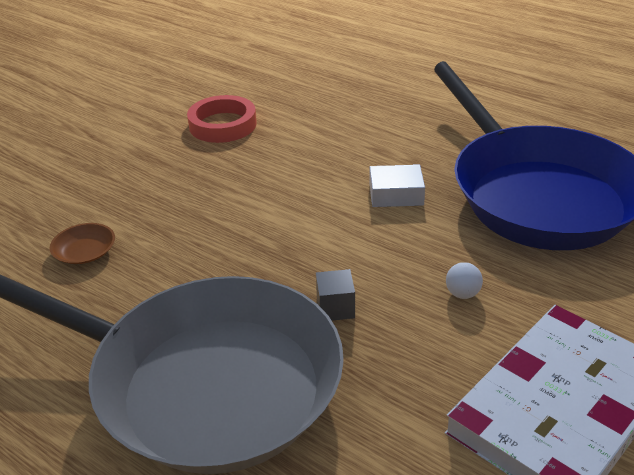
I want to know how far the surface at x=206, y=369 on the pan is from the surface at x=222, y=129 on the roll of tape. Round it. ~45 cm
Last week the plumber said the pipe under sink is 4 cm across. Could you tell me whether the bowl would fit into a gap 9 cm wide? yes
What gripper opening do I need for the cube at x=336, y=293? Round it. ~4 cm
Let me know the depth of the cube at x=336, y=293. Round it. ~81 cm
